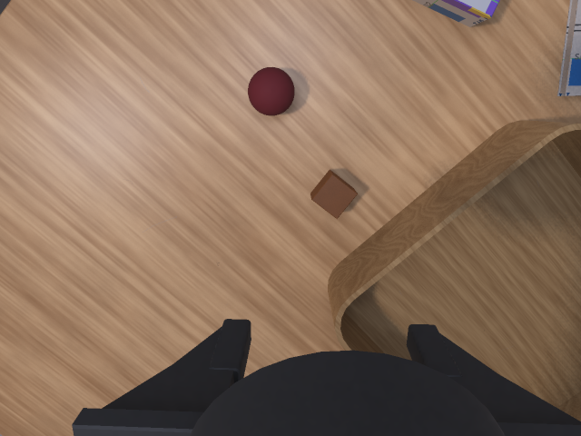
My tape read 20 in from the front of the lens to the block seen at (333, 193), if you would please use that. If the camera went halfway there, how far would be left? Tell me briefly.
That would be 10 in.
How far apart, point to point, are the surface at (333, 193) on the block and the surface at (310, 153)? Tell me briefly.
Straight line: 2.5 in.
